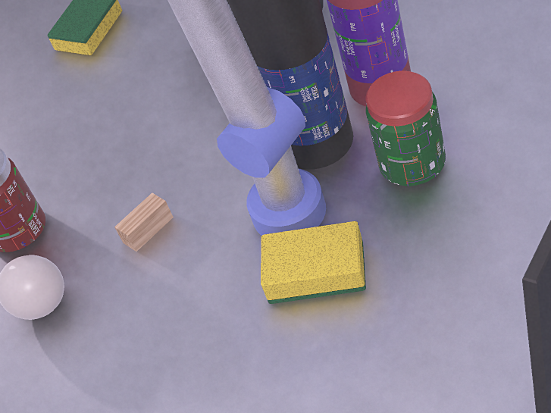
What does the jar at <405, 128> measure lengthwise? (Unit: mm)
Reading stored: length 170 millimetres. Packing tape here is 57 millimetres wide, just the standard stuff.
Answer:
170 millimetres
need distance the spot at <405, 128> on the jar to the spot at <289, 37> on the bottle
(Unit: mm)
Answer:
207 millimetres
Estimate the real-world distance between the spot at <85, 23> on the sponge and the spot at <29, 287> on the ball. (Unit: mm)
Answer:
603 millimetres
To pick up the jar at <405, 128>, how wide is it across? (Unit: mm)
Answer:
100 millimetres
